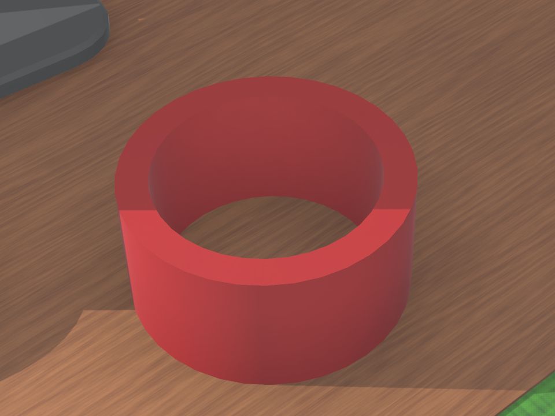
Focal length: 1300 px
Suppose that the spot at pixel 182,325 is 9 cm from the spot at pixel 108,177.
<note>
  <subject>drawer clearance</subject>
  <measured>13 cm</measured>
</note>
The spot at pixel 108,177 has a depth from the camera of 45 cm.
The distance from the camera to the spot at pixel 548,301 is 40 cm.
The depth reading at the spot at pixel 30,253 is 42 cm.
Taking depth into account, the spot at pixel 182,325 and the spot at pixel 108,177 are 9 cm apart.
